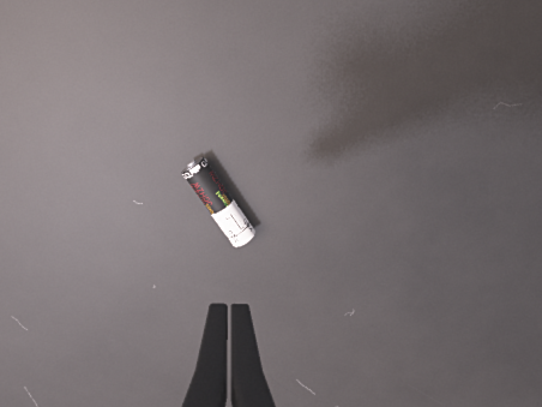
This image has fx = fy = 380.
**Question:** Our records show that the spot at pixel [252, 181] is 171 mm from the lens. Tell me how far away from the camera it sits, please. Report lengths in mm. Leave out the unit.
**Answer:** 171

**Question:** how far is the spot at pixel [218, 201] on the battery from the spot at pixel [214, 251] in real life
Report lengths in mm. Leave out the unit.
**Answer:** 33

